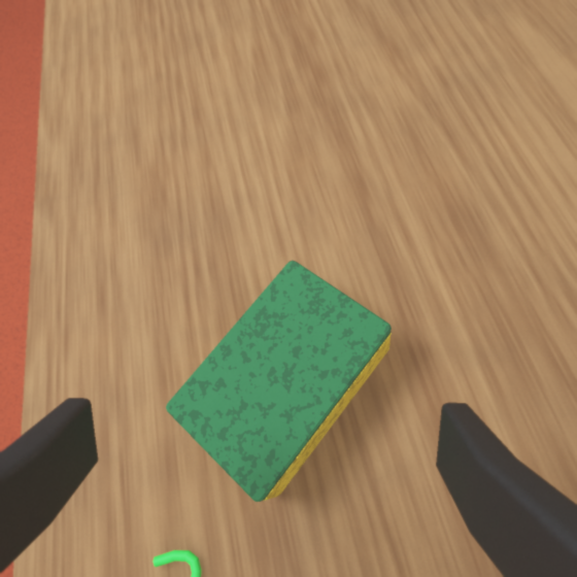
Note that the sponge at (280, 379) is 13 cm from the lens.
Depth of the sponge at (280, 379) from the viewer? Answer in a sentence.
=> The sponge at (280, 379) has a depth from the camera of 13 cm.
